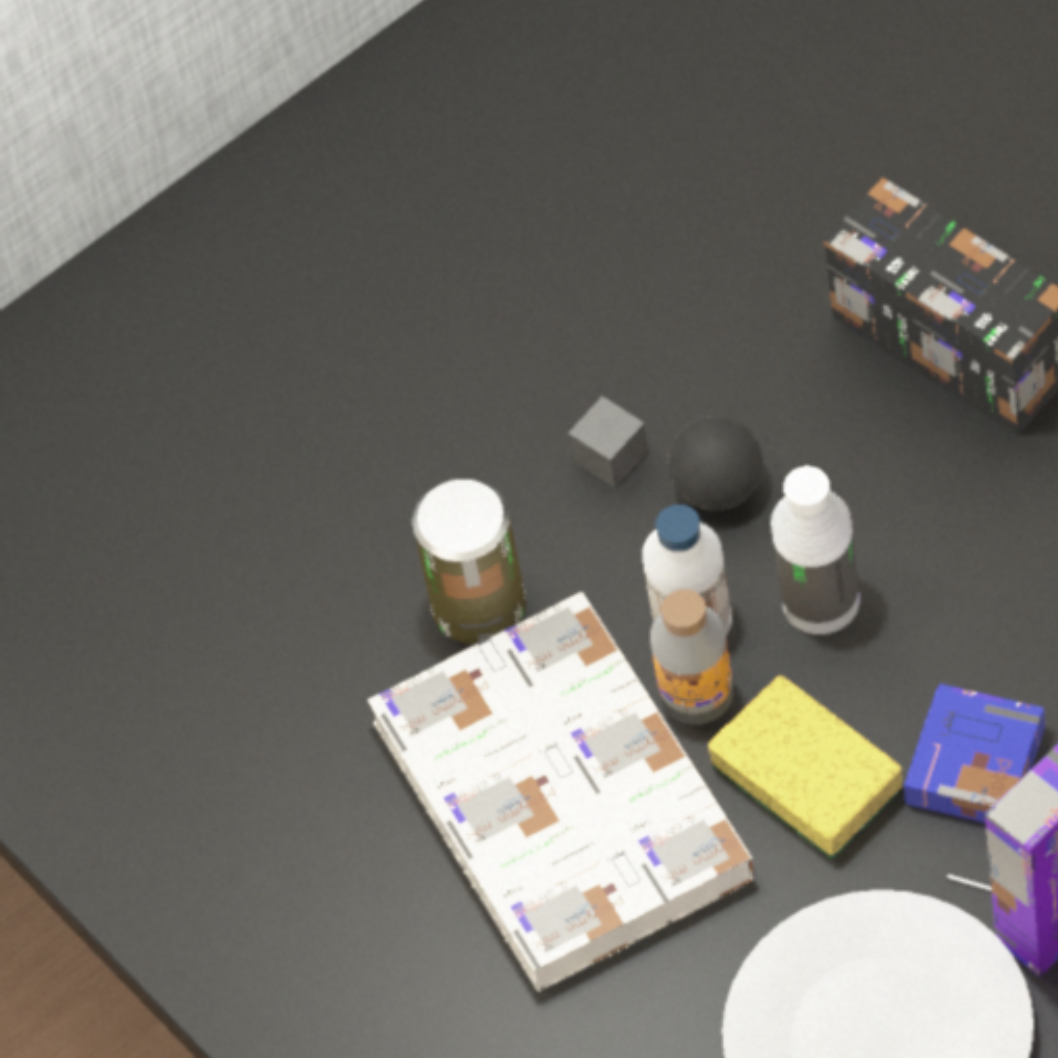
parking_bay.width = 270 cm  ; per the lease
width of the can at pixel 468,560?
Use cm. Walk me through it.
Distance from the camera ≈ 458.3 cm
Endpoints: (422, 570), (515, 551)
Size in pixels = √((515 − 422)² + (570 − 551)²) = 95 px
Focal length ≈ 6700 px
True size = distance from the camera × size in pixels / focal length = 458.3 × 95 / 6700 = 6.5 cm
